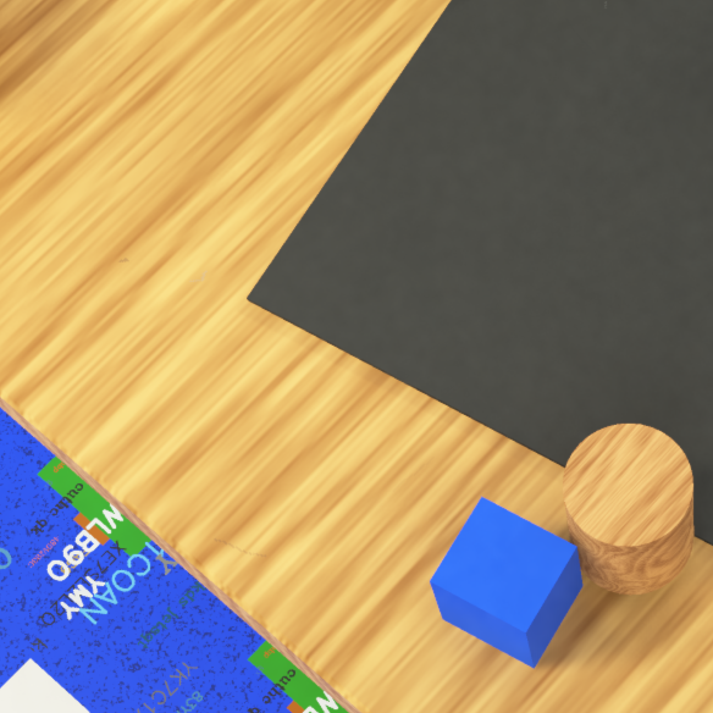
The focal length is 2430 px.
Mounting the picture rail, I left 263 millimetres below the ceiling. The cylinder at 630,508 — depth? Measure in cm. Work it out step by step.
Physical size ≈ 3.6 cm
Endpoints: (565, 509), (692, 509)
Size in pixels = 692 − 565 = 127 px
Depth = focal length × physical size / size in pixels = 2430 × 3.6 / 127 = 68.9 cm
